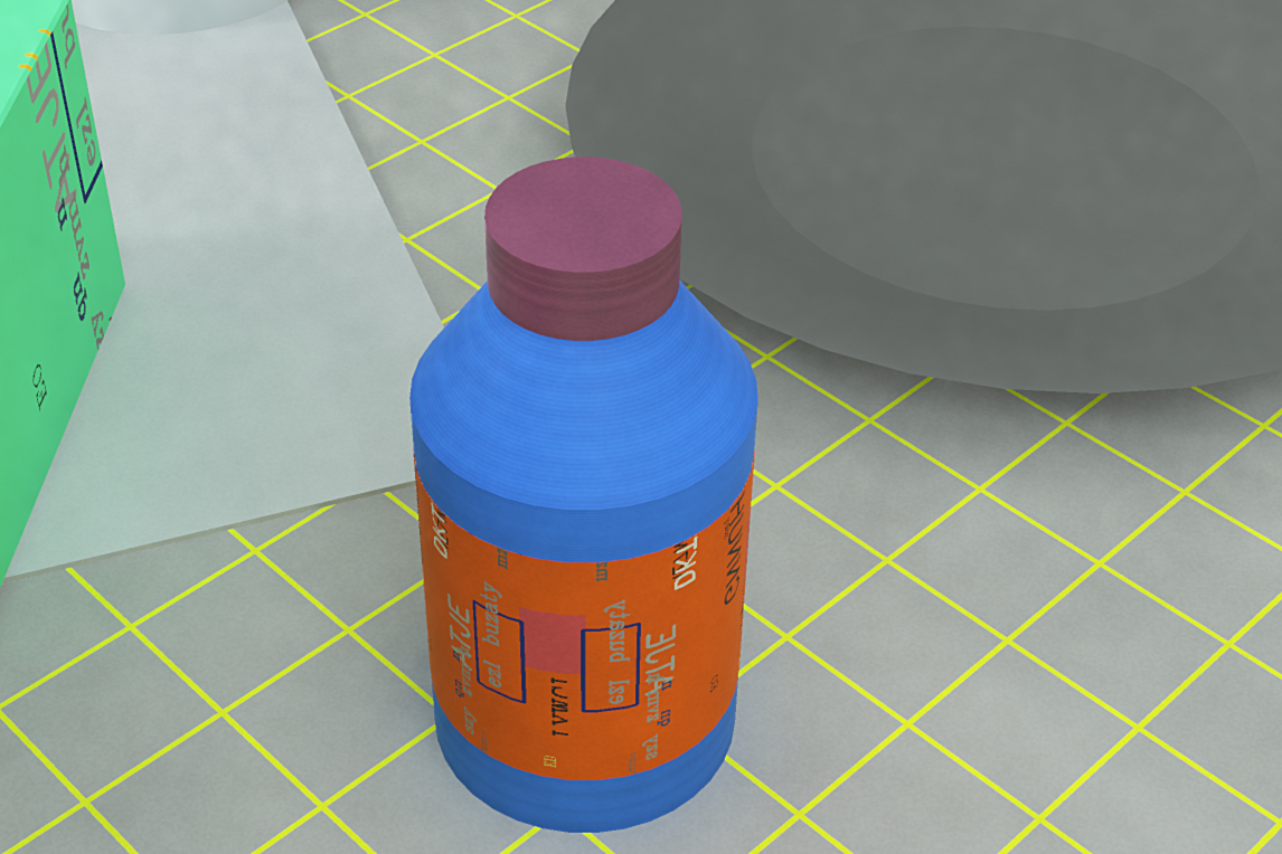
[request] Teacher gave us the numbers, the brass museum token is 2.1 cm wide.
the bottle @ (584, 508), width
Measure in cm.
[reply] 5.5 cm
